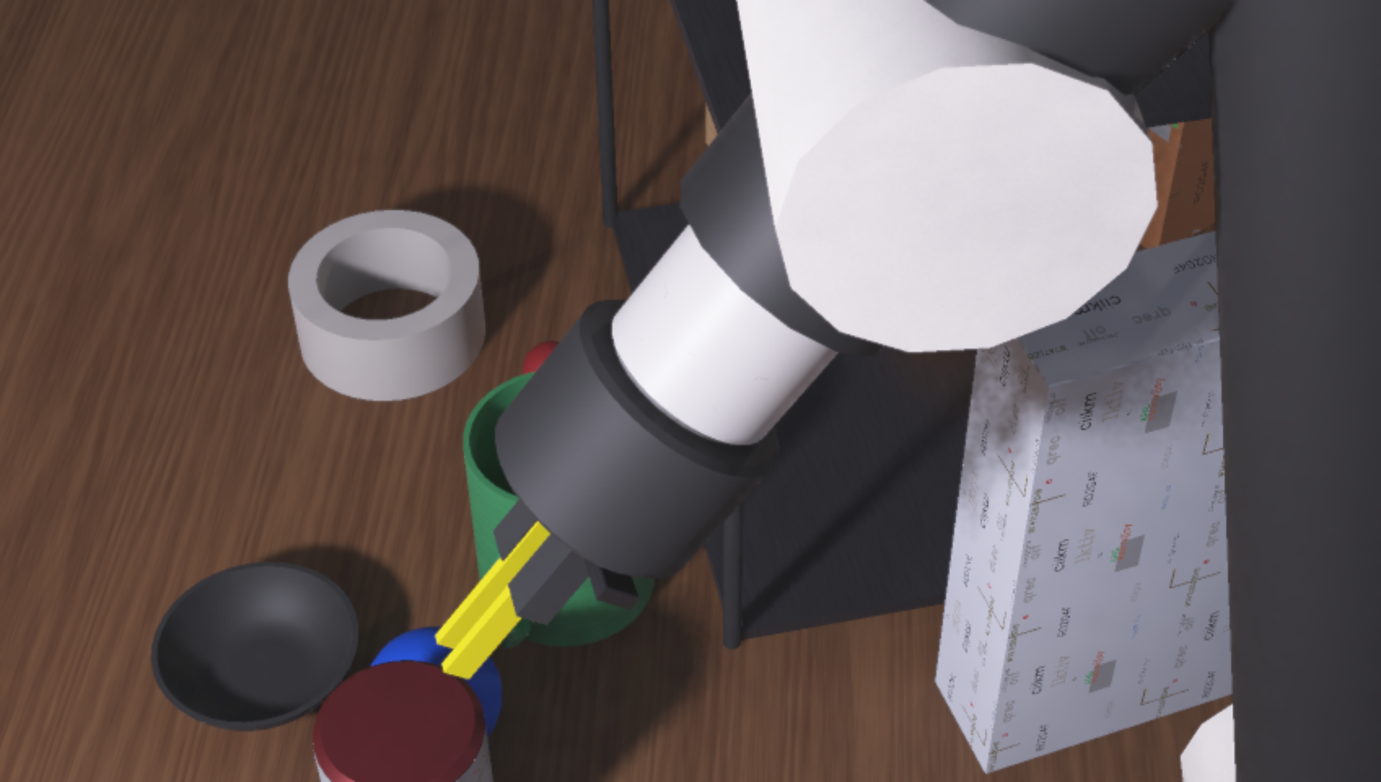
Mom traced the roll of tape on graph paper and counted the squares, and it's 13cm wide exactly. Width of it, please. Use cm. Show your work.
Real span = 13.0 cm (from the question)
There's nothing to calculate: the width is 13.0 cm.
